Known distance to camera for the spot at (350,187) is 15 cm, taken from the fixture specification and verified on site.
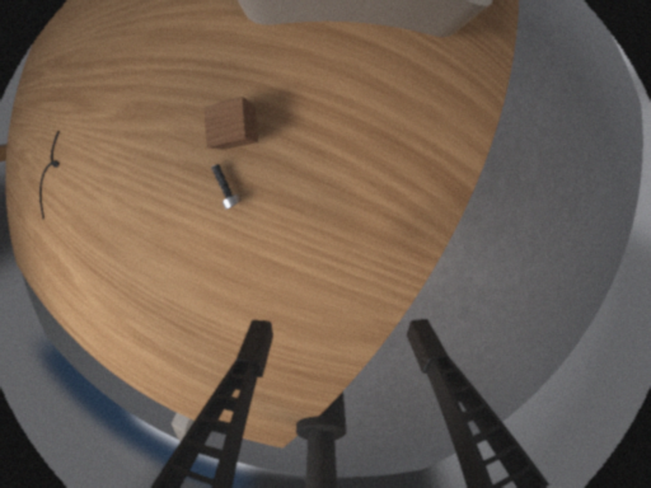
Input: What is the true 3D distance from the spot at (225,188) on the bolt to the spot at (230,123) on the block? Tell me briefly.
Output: 4.7 cm
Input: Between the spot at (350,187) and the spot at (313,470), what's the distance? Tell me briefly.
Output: 34.1 cm
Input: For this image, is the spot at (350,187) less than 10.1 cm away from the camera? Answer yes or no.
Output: no
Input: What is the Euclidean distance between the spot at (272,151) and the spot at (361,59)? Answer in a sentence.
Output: It comes to 9.5 cm.
